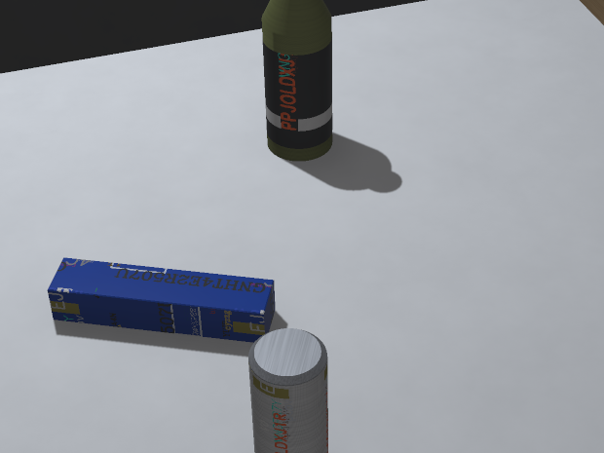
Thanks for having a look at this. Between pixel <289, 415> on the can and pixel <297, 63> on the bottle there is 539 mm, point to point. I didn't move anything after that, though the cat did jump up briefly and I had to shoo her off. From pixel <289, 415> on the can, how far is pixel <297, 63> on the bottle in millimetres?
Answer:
Straight line: 539 mm.
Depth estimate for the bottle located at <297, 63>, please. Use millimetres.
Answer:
1481 mm.
